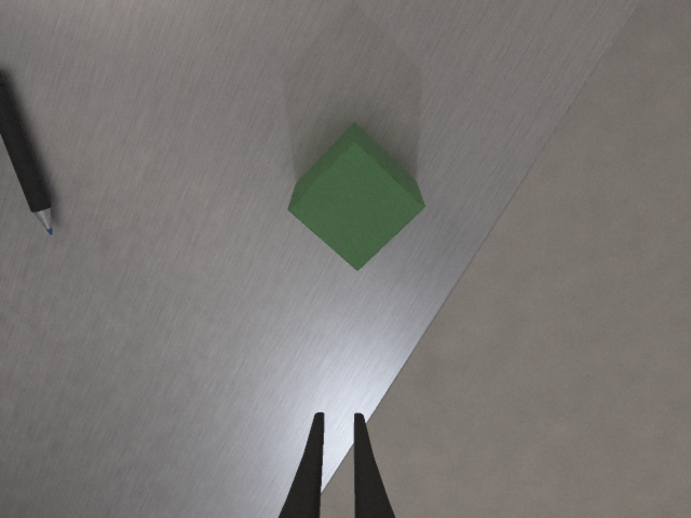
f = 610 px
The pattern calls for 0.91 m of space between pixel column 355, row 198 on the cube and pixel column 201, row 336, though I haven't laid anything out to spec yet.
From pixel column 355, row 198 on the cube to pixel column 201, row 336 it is 0.155 m.
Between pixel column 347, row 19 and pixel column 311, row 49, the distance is 0.024 m.
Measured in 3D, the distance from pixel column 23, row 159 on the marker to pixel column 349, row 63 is 0.188 m.
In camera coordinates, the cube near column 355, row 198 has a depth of 0.306 m.
